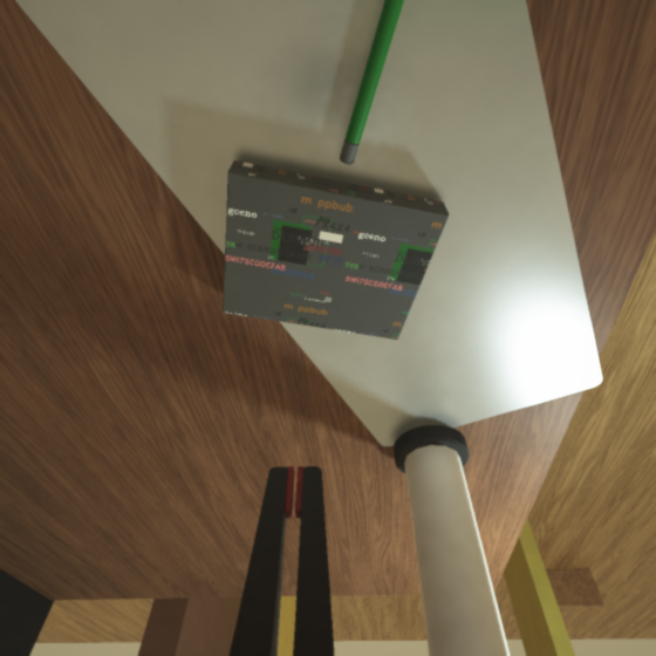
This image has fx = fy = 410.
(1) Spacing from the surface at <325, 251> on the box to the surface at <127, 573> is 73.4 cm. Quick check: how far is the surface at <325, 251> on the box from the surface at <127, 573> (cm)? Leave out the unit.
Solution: 73.4
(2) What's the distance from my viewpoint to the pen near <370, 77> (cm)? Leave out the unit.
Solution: 21.9
